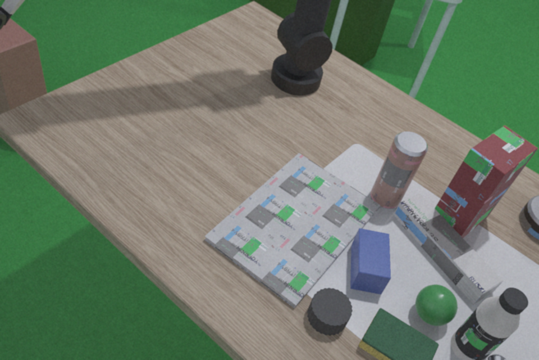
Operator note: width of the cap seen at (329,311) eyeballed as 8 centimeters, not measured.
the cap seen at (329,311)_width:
6 centimeters.
